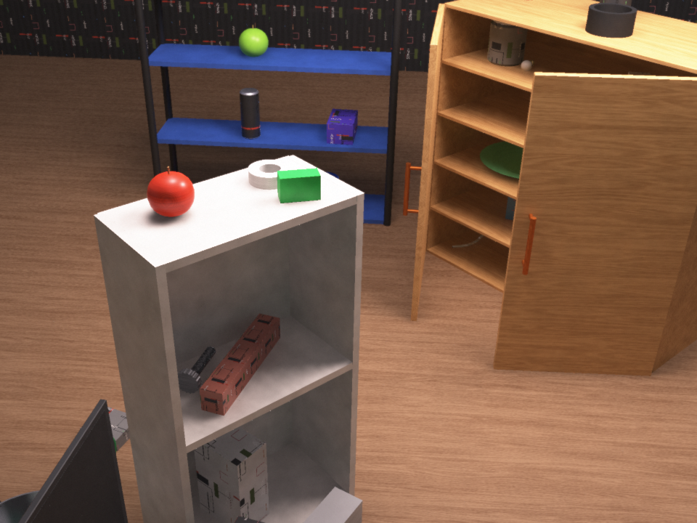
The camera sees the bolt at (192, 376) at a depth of 118.8 cm.
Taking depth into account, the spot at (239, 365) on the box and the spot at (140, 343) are 17.5 cm apart.
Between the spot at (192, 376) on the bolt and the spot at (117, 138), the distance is 185.8 cm.
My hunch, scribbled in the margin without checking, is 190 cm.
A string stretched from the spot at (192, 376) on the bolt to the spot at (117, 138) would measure 185.8 cm.
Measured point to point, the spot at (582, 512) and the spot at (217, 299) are 74.4 cm apart.
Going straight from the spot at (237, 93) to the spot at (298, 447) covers 206.4 cm.
